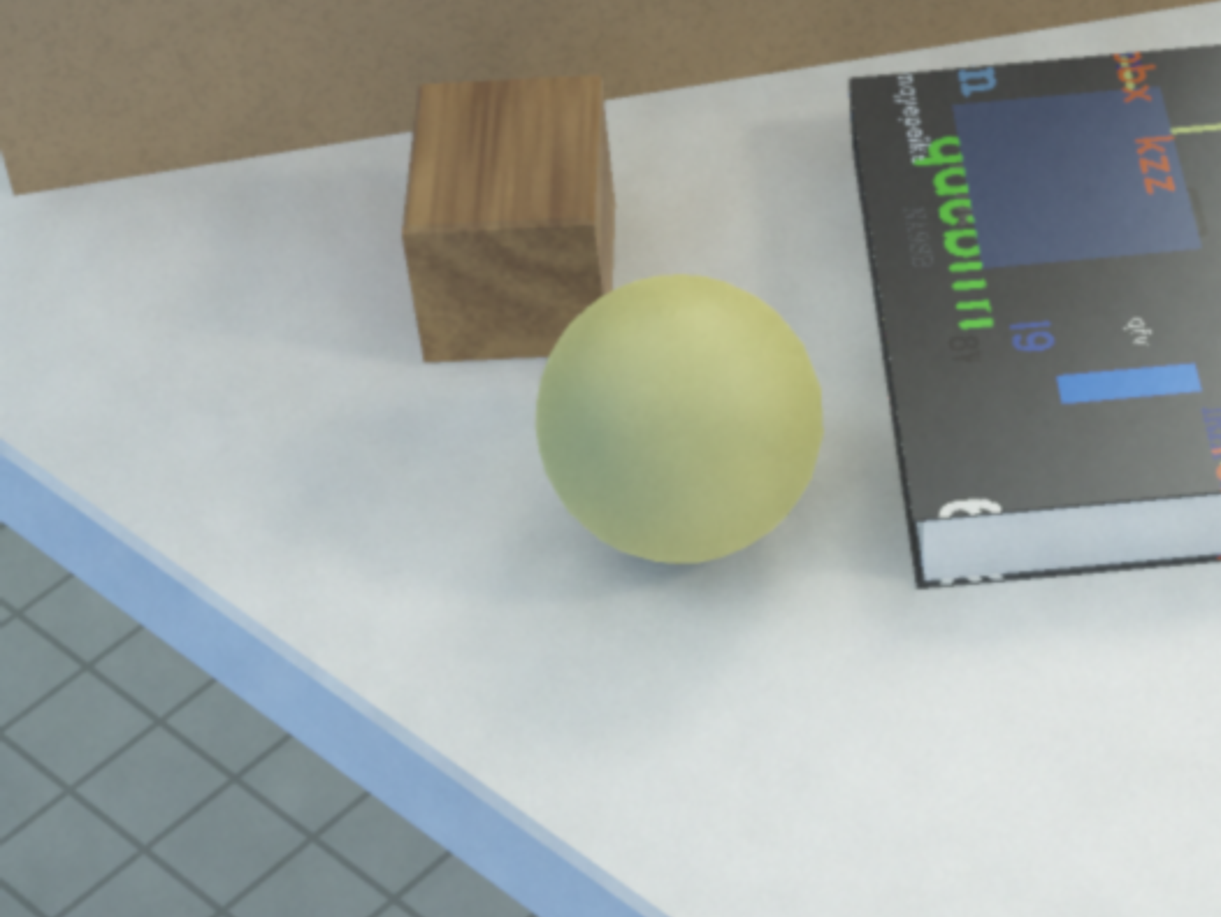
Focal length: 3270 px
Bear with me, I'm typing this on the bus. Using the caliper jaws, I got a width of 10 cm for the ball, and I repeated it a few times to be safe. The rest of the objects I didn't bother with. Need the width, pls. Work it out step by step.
Physical size = 10.0 cm, as given
So the width is 10.0 cm.
